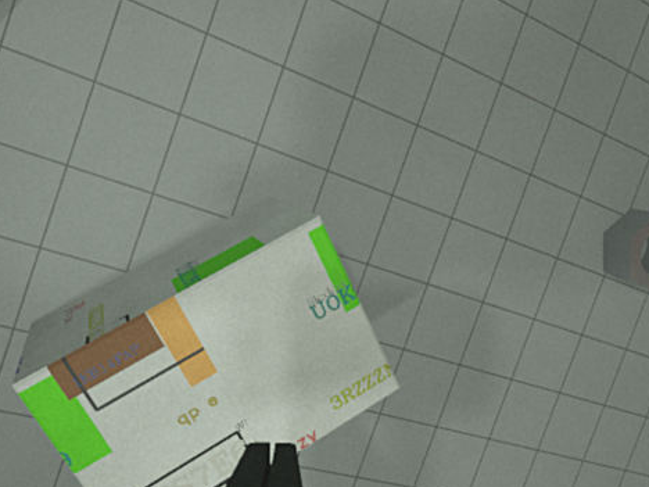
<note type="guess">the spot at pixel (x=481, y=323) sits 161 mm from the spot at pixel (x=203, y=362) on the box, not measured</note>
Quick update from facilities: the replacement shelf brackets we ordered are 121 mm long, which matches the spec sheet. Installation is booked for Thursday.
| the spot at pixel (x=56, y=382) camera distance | 138 mm |
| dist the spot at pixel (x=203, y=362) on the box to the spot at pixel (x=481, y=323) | 117 mm |
